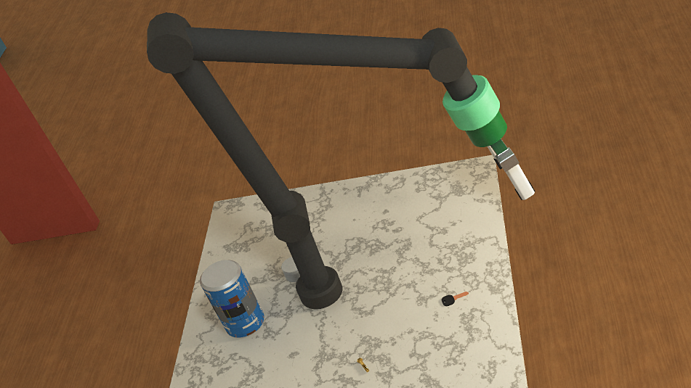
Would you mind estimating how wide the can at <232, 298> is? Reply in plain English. In reality, the can at <232, 298> is 0.2 feet wide.
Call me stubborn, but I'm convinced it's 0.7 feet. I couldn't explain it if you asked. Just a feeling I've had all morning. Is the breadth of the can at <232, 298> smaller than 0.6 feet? Yes
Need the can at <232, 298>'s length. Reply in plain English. The overall length of the can at <232, 298> works out to 0.4 feet.
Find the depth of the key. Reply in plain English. The z-distance from the camera to the key is 4.4 feet.
